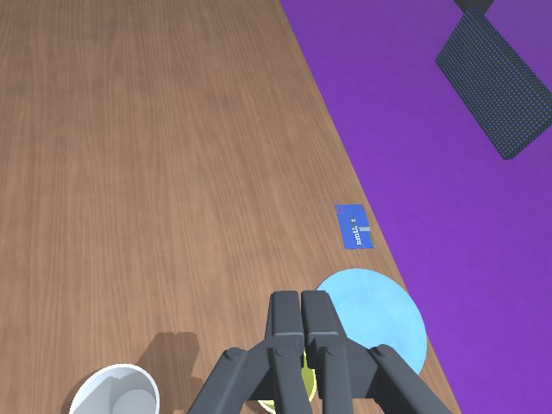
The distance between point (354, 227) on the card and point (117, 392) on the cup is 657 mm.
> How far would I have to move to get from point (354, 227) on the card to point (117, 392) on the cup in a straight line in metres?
I get 0.657 m.
